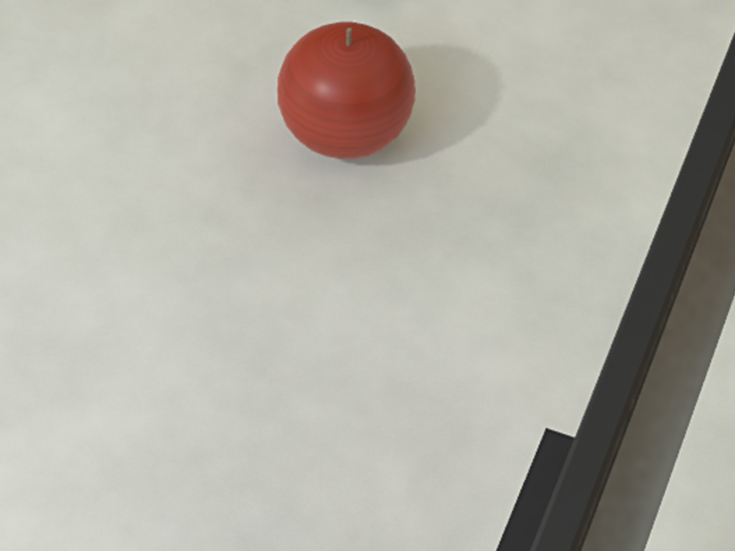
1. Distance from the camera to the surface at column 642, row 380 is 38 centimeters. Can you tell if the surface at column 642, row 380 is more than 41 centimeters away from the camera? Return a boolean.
false
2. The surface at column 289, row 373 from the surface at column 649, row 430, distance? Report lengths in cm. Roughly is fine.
Straight line: 43 centimeters.
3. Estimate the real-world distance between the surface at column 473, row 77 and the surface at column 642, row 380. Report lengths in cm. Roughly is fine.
62 centimeters
